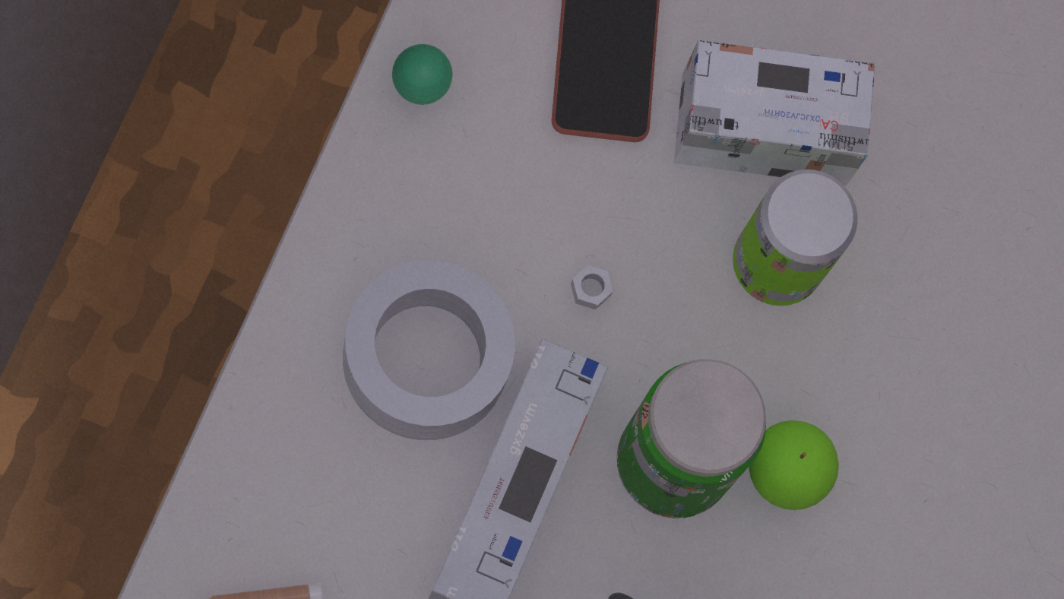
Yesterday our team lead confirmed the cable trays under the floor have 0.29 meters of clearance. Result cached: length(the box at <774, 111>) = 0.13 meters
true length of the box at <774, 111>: 0.13 meters
